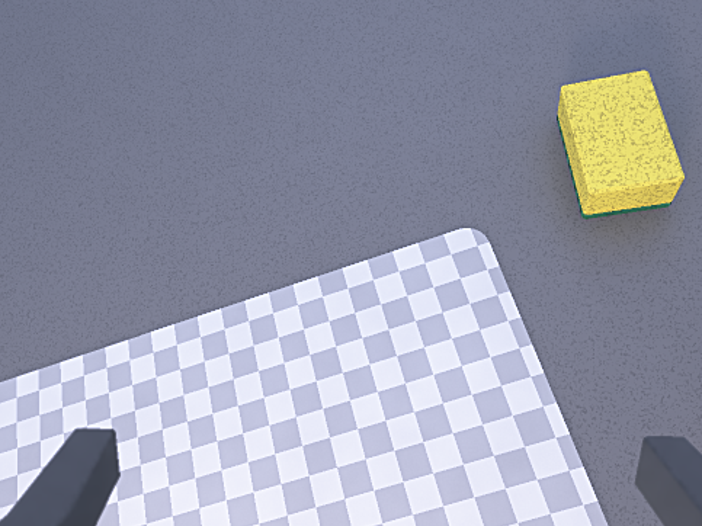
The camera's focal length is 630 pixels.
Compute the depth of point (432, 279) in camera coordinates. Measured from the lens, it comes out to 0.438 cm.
Roughly 0.438 m. The 0.438 cm figure must have the wrong number or unit.

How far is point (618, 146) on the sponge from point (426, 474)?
0.239 m

